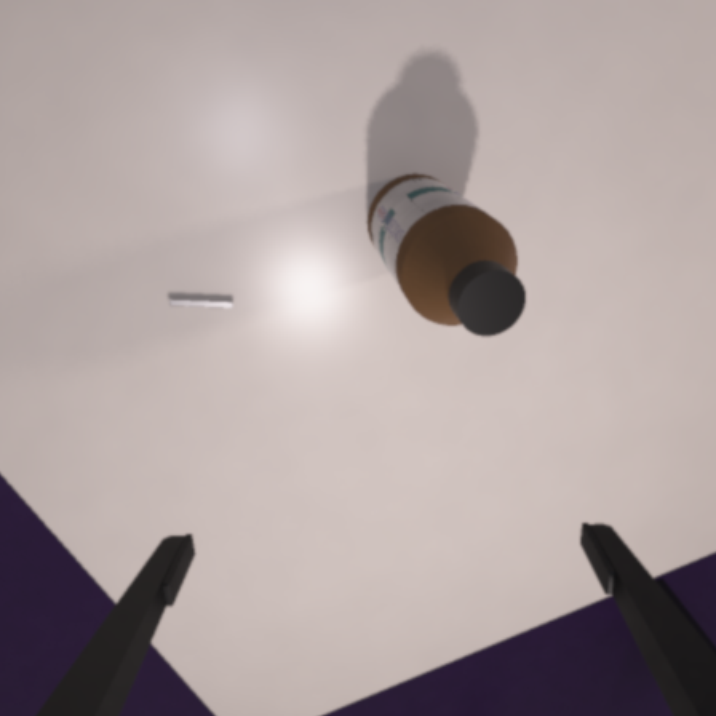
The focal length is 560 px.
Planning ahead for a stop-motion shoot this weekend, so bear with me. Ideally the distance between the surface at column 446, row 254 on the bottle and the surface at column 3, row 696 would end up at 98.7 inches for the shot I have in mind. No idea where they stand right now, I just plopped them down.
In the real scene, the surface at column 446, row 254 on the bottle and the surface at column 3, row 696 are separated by 77.5 inches, point to point.
